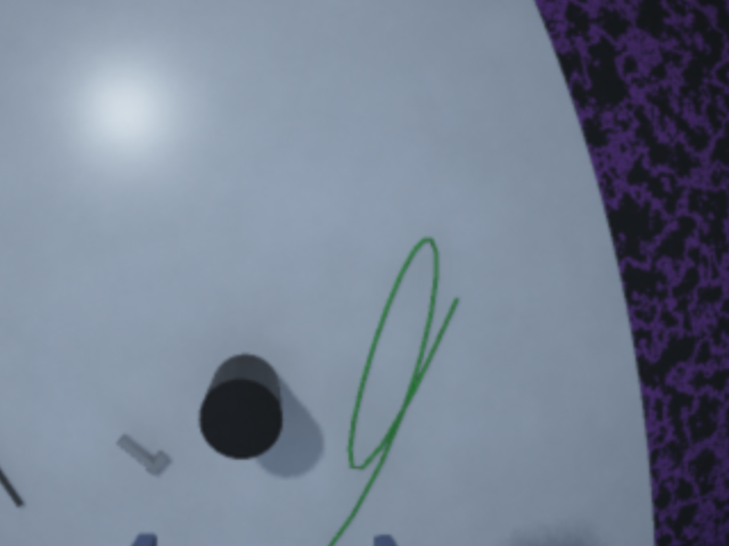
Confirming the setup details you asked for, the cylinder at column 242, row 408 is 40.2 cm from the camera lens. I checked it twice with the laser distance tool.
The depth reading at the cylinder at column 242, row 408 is 40.2 cm.
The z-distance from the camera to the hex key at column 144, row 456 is 48.6 cm.
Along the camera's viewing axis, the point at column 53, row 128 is 47.6 cm out.
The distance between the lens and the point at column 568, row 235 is 55.7 cm.
